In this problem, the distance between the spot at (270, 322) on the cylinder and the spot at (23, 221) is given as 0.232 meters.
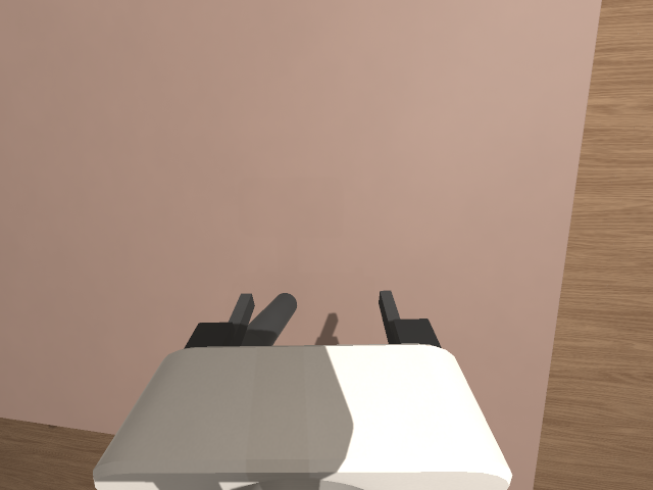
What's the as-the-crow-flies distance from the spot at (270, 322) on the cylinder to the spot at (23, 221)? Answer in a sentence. I get 0.232 meters.
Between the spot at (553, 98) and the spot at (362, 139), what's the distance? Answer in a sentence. I get 0.111 meters.
